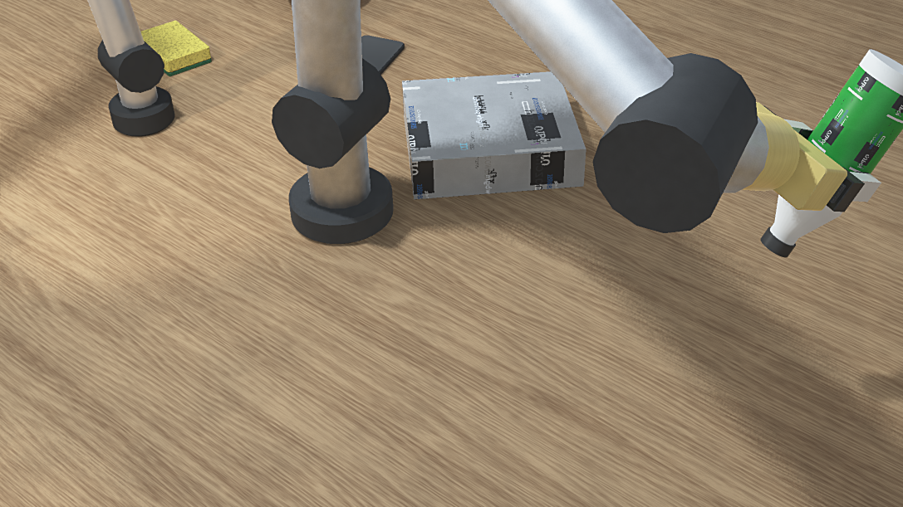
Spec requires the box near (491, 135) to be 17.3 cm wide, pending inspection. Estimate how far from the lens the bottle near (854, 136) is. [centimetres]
around 93.5 cm

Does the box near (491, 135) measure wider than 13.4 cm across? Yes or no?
yes

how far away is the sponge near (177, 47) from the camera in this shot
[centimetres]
around 154.7 cm

